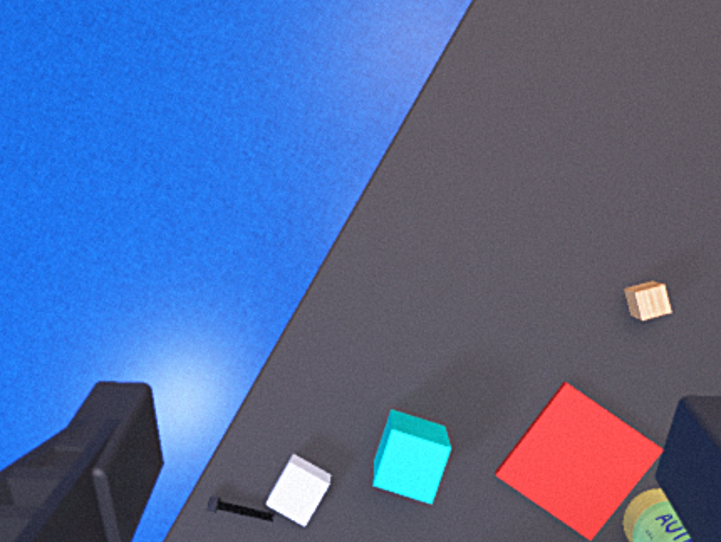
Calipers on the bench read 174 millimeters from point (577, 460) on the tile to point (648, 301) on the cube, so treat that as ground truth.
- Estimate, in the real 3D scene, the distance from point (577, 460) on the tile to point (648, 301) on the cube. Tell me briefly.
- No need to estimate: it's 174 millimeters.
